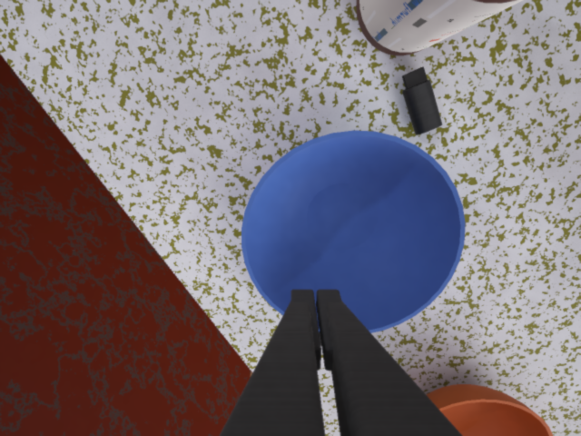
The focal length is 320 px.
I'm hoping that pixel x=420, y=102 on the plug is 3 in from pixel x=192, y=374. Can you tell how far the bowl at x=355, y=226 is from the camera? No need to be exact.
~10 in

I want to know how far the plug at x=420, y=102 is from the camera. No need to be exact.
~9 in

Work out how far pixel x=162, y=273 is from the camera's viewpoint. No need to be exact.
~33 in

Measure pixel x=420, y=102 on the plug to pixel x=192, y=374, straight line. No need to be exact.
~30 in

